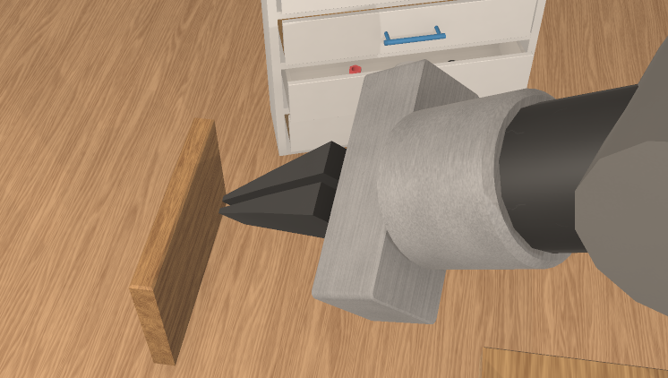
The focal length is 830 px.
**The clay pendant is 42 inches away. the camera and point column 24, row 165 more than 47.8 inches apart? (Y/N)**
Y

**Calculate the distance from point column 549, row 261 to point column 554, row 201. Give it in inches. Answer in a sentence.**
The Euclidean distance from point column 549, row 261 to point column 554, row 201 measures 1.5 inches.

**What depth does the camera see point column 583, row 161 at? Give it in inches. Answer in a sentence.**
The distance between the lens and point column 583, row 161 is 10.5 inches.

